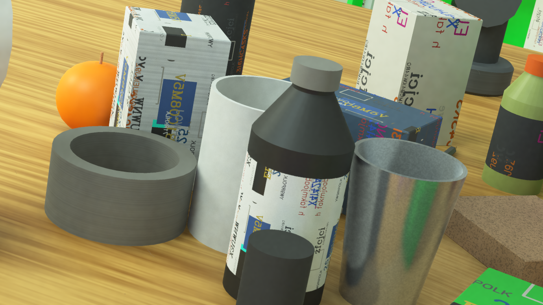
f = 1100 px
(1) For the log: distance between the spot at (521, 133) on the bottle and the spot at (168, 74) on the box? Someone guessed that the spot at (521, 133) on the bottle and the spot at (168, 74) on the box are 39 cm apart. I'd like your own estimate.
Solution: 33.4 cm
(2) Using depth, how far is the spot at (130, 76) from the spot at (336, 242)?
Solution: 19.3 cm
